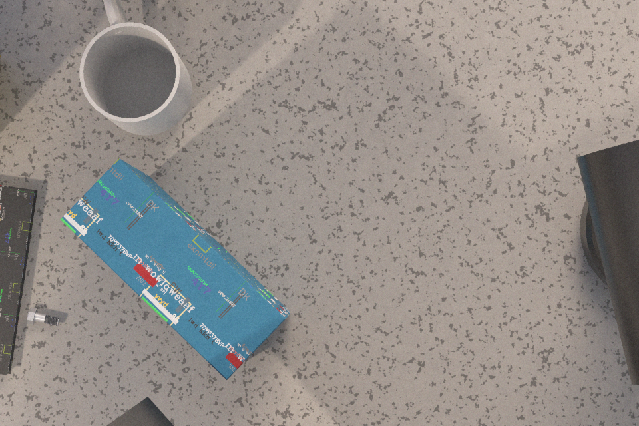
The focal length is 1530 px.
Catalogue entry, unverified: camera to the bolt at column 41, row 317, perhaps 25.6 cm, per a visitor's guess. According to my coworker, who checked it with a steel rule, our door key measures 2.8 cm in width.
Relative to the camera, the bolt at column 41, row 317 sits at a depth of 127.2 cm.
